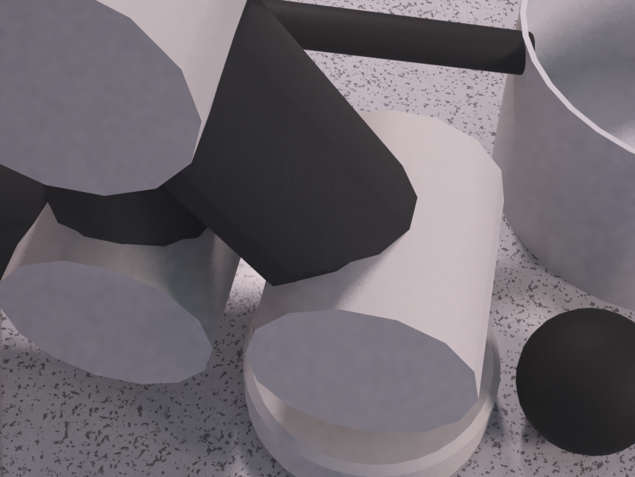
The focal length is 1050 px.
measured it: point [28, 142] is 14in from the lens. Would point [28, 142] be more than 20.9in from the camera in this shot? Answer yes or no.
no
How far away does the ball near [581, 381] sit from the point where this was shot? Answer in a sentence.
The camera depth at the ball near [581, 381] is 19in.
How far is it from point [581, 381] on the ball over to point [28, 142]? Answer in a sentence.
A straight line from point [581, 381] on the ball to point [28, 142] would be 10.7in long.
